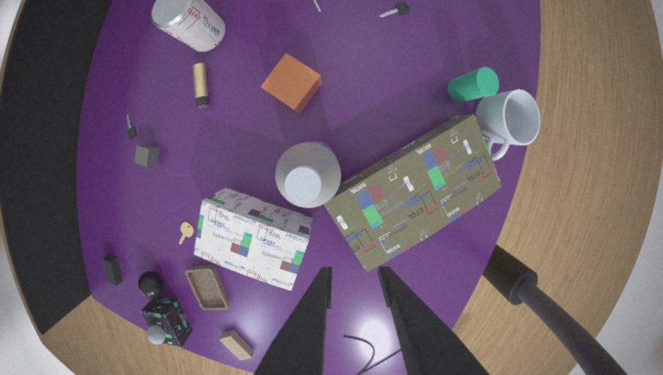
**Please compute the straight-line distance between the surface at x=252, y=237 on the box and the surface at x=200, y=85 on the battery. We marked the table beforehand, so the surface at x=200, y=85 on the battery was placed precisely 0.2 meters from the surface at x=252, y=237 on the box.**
0.2 meters

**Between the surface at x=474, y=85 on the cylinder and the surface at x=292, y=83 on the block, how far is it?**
~0.197 meters

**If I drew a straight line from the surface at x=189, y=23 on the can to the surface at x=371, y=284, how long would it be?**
~0.406 meters

